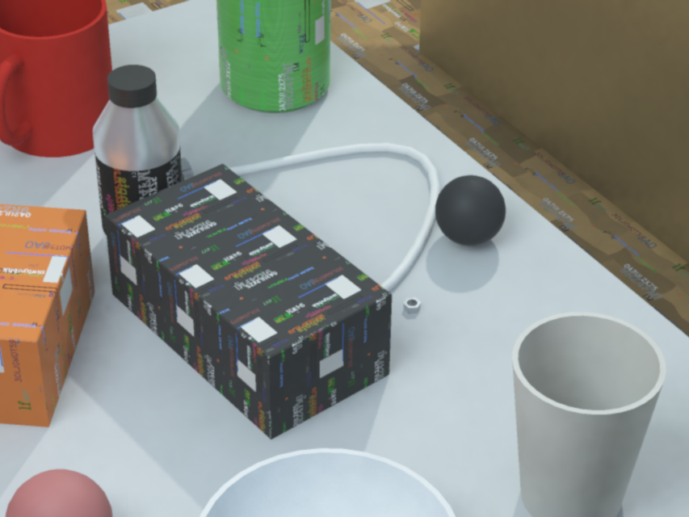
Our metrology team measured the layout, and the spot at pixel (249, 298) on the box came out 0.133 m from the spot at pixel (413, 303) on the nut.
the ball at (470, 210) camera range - 1.055 m
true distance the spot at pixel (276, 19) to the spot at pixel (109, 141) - 0.189 m
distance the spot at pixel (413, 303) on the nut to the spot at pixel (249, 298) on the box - 0.133 m
